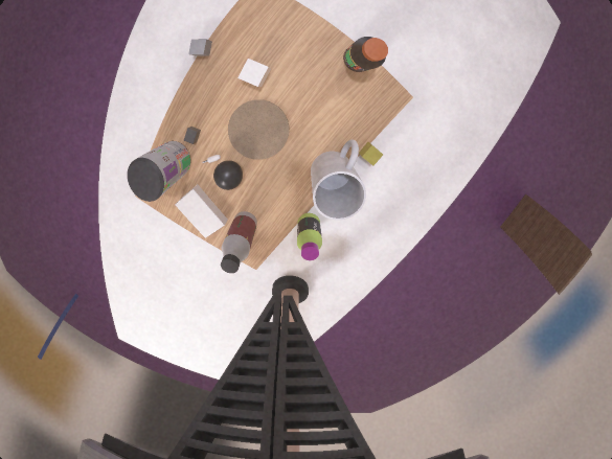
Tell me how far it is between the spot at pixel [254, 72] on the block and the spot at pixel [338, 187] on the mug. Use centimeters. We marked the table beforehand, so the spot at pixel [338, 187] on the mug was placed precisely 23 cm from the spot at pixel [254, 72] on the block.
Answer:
Straight line: 23 cm.
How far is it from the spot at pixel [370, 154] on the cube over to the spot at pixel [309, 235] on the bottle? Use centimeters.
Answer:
I get 16.1 cm.
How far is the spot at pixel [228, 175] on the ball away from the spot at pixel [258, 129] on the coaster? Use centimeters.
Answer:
I get 8.6 cm.
